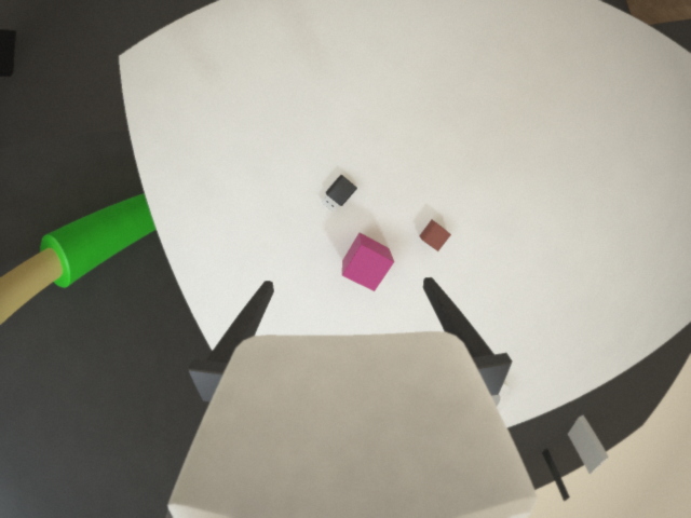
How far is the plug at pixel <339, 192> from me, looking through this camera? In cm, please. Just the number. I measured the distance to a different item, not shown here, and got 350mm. 24.8
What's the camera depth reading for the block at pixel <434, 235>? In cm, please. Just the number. 25.7
